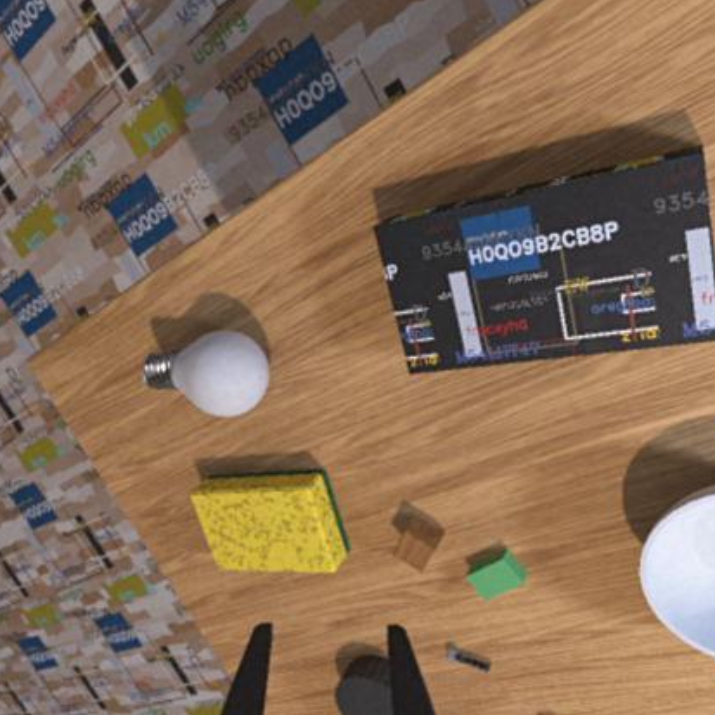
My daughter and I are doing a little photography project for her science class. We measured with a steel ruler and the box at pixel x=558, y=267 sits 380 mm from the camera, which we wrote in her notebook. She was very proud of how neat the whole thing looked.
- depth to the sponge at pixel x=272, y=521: 529 mm
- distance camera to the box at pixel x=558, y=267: 380 mm
